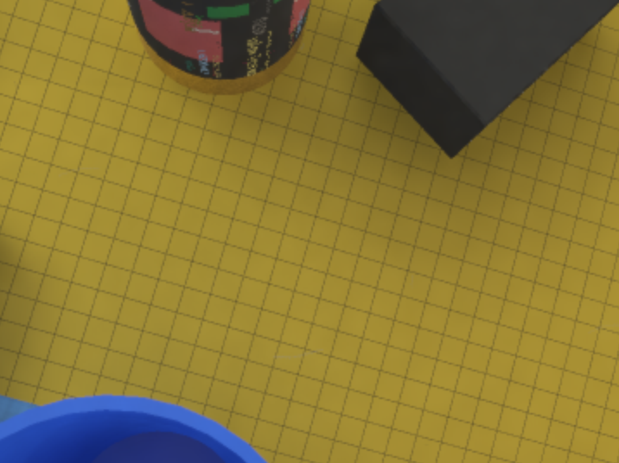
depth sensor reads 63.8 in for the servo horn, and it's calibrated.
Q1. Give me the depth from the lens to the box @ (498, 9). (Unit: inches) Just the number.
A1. 9.5

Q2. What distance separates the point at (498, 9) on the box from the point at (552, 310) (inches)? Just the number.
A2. 4.1

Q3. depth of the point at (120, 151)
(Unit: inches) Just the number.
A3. 10.4

